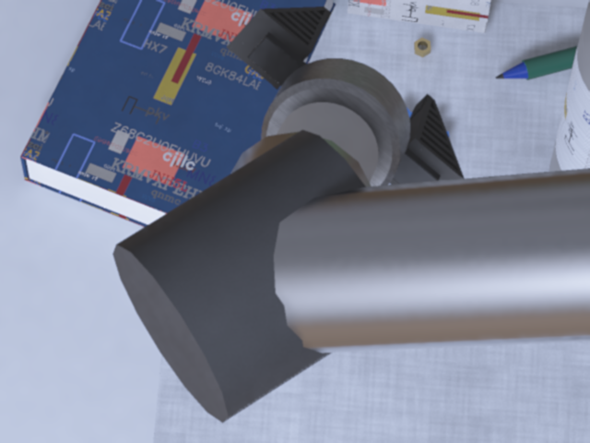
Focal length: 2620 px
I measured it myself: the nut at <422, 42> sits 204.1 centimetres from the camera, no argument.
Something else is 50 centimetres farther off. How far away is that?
254.1 centimetres

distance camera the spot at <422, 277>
about 132.2 centimetres

